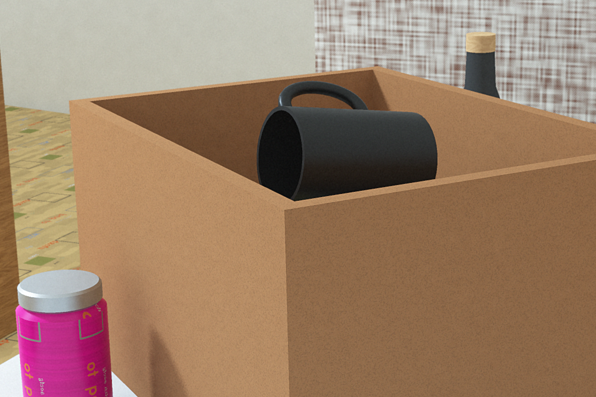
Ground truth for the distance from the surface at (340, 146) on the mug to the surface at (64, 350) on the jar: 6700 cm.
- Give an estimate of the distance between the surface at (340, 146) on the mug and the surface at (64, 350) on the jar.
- About 25.2 cm, going by the photo. Is 6700 cm a typo?
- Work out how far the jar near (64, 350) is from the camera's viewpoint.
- 96.9 cm
